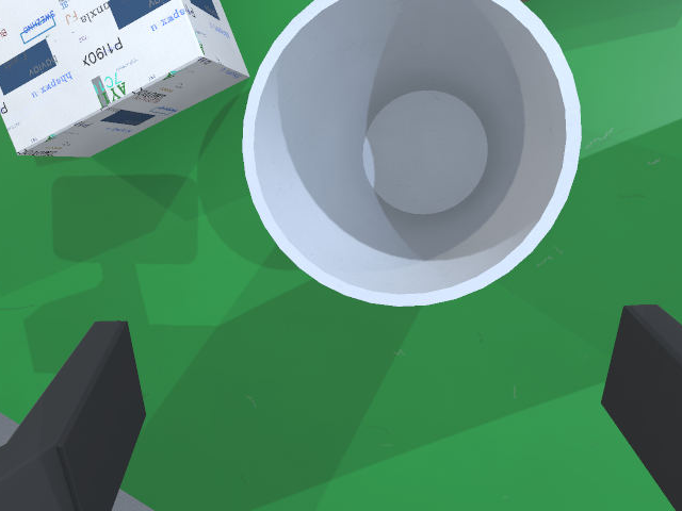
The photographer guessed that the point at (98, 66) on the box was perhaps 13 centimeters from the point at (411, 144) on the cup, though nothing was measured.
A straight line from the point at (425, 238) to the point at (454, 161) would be 5.1 centimeters long.
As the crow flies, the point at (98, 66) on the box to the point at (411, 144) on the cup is 12.2 centimeters.
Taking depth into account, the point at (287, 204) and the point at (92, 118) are 10.6 centimeters apart.
